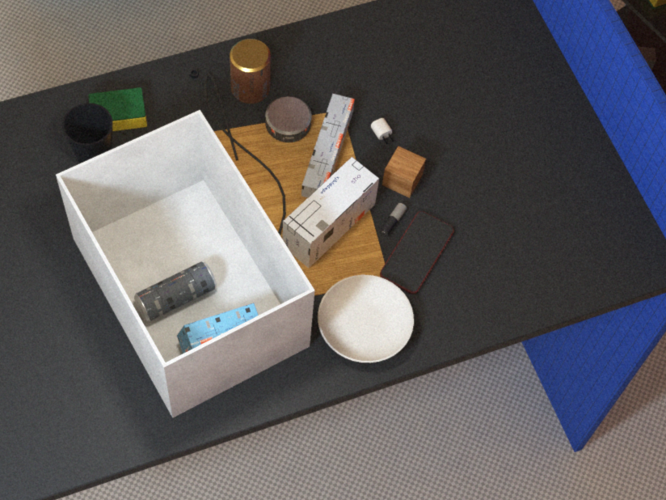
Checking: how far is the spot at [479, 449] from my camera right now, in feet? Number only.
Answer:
10
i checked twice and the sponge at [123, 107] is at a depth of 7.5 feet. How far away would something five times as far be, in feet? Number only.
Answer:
37.5
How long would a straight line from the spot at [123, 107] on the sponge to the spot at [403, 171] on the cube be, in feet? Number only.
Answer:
1.7
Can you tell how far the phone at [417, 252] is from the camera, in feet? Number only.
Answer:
7.3
